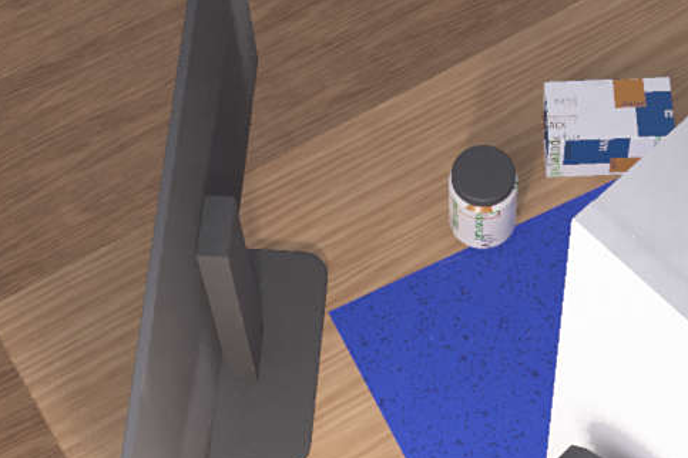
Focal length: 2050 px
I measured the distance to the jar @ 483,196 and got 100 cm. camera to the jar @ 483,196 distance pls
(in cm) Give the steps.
Depth = 100.0 cm (as stated)
No estimate is needed, so the answer is 100.0 cm.
